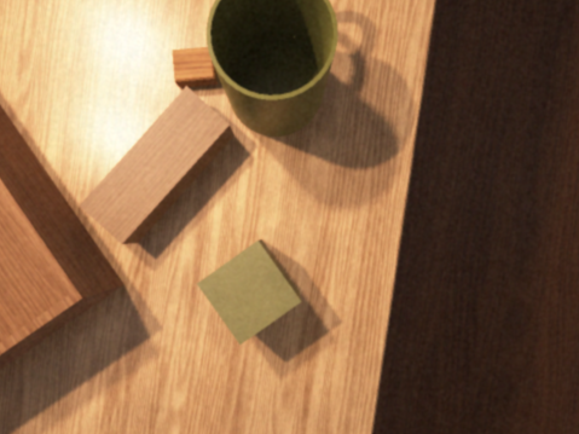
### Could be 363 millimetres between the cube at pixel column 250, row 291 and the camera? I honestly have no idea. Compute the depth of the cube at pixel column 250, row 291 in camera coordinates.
Around 332 millimetres.

